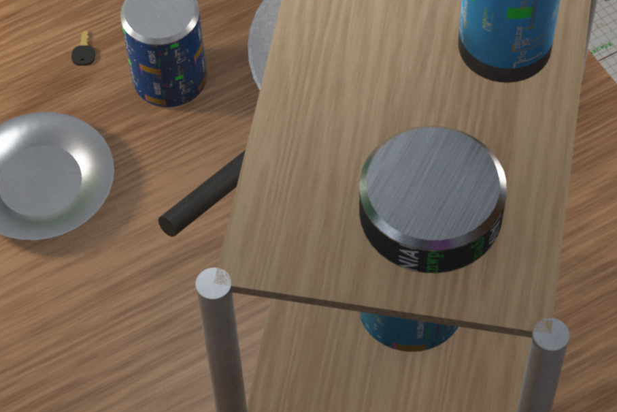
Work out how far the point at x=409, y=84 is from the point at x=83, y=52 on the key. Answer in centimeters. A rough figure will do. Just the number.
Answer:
70
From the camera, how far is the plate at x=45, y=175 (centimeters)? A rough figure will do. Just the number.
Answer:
160
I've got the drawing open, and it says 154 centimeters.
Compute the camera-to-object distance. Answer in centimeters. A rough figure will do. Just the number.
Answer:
154
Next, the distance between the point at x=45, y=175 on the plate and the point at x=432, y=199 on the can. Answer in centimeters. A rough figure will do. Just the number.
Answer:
69
